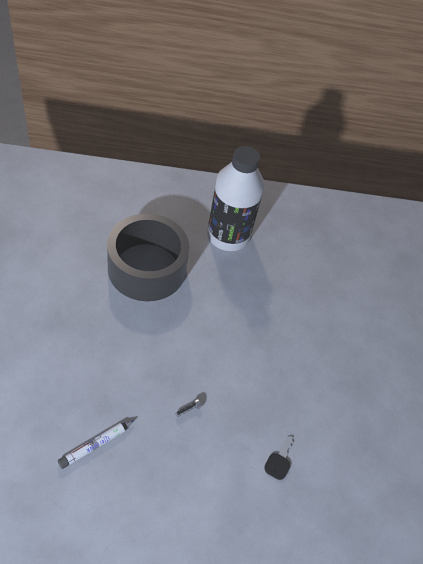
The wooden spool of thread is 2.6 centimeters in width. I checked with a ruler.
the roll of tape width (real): 9 centimeters
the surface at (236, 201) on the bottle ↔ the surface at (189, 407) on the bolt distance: 24 centimeters
